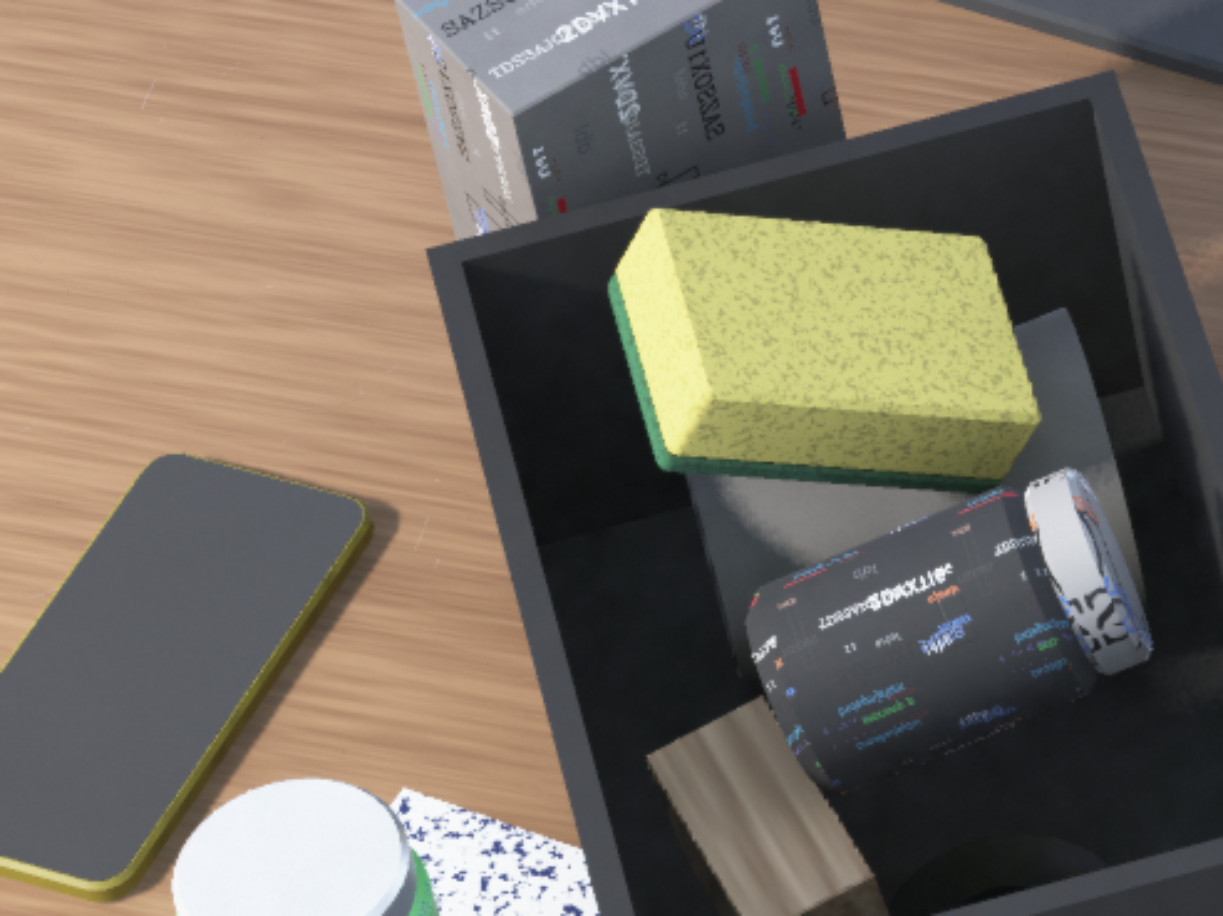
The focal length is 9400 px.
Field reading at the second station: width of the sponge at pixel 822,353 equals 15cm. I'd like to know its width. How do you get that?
Physical size ≈ 15.0 cm (given)
No estimate is needed, so the answer is 15.0 cm.
